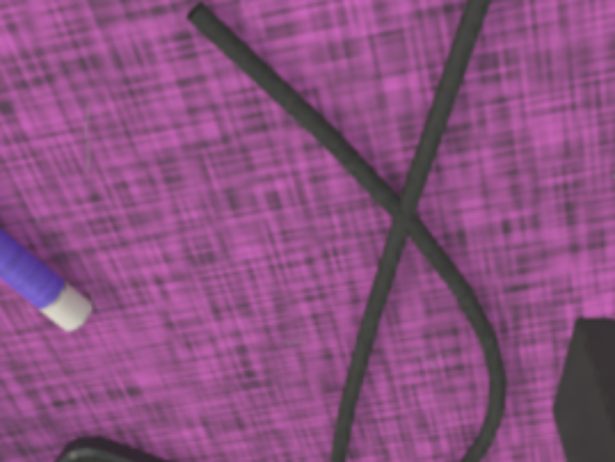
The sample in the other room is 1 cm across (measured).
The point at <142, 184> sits 25.5 cm from the camera.
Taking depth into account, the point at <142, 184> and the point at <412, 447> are 12.6 cm apart.
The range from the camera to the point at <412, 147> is 24.8 cm.
